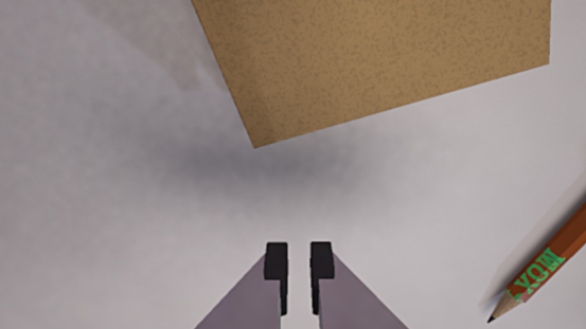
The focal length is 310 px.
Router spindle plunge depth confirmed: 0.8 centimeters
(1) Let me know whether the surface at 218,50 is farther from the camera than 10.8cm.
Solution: nope
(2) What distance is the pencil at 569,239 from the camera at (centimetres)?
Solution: 13.3
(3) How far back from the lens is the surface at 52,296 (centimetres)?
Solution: 18
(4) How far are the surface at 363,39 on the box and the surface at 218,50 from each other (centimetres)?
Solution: 4.2
